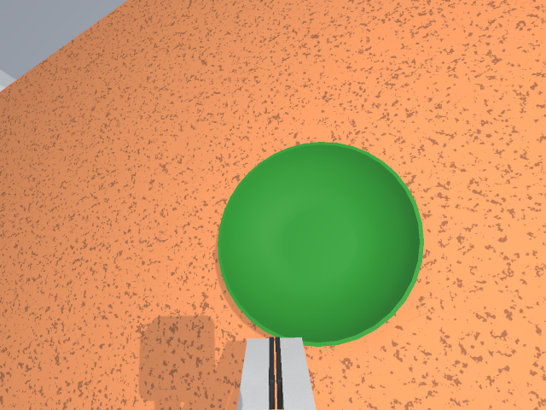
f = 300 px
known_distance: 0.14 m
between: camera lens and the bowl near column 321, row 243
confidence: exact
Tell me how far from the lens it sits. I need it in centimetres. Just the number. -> 14
